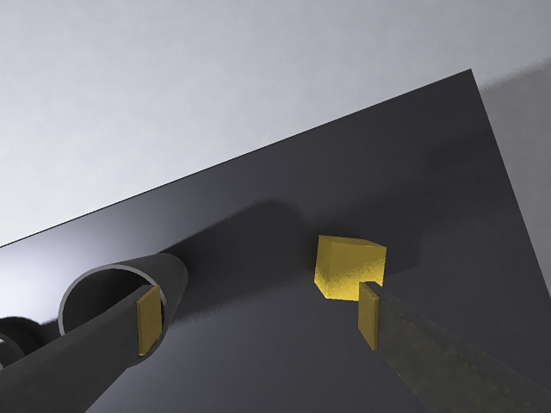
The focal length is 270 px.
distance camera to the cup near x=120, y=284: 0.262 m.
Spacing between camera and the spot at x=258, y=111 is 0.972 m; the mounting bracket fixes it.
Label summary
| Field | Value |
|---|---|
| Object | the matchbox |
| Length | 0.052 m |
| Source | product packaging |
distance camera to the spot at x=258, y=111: 0.972 m.
